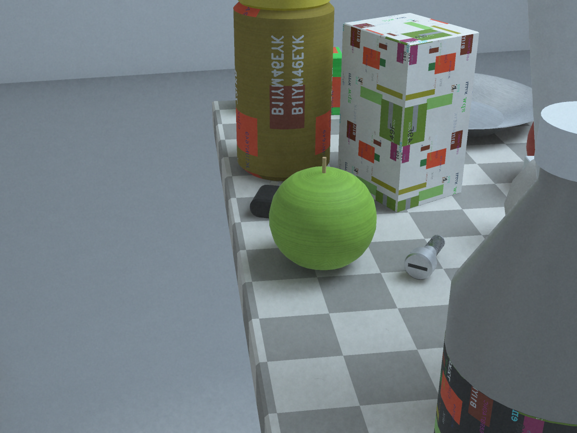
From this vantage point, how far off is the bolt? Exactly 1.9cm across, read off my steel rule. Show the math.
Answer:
Actual size = 1.9 cm (as stated)
Edge pixels: (415, 248), (437, 264)
Apparent size = √((437 - 415)² + (264 - 248)²) = 27 px
Focal length ≈ 790 px
Distance = focal length · actual size / apparent size = 790 · 1.9 / 27 = 55.6 cm
